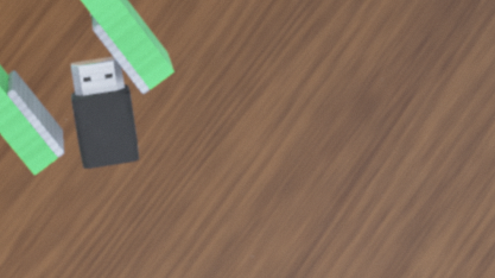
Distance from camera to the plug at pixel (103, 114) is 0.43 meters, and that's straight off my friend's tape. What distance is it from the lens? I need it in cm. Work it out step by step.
Depth ≈ 43.0 cm, as given
Answer: 43.0 cm
